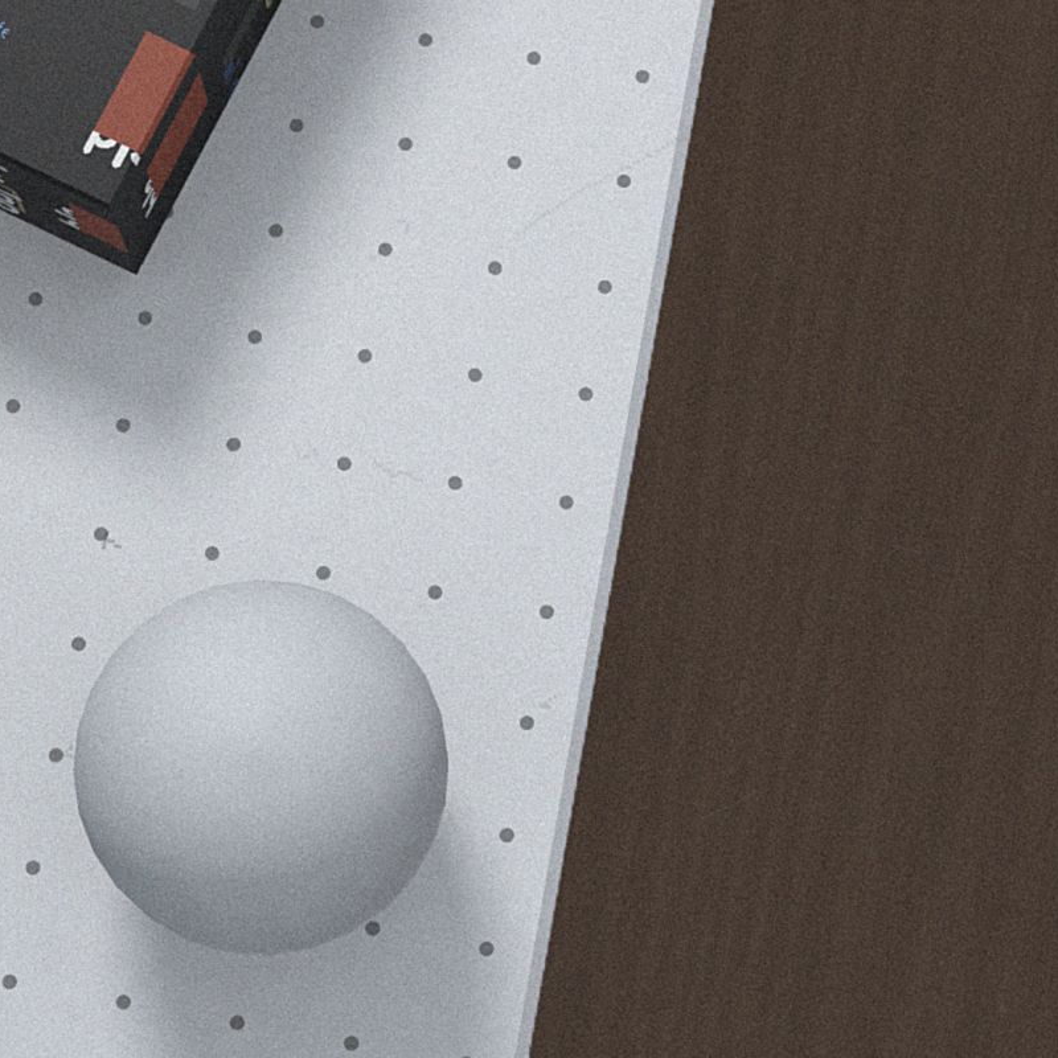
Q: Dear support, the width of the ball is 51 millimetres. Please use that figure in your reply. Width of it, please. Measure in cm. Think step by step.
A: True size: about 5.1 cm, as given
Answer: 5.1 cm
